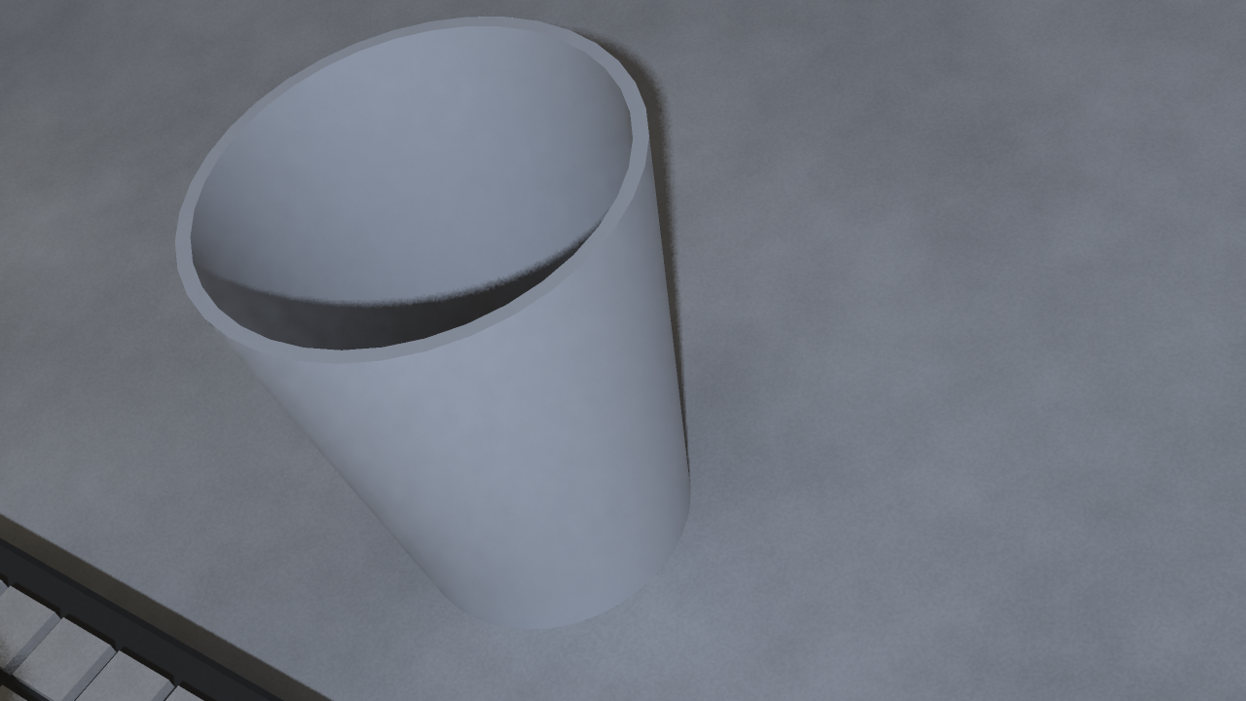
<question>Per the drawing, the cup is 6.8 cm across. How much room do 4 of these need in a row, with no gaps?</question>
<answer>27.2 cm</answer>
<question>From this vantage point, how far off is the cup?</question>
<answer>30.7 cm</answer>
